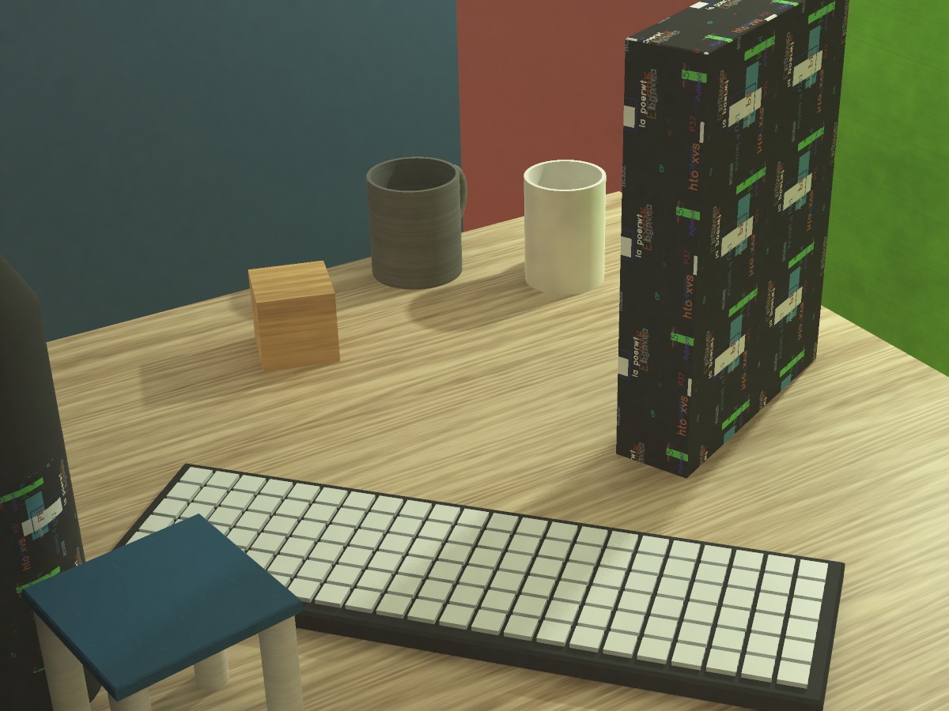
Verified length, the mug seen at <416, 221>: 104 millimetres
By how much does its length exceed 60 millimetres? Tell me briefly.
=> That would be 44 millimetres.
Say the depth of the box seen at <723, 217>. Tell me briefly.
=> The box seen at <723, 217> is at a depth of 875 millimetres.
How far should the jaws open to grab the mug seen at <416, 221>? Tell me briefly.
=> Edge to edge, the mug seen at <416, 221> spans 68 millimetres.
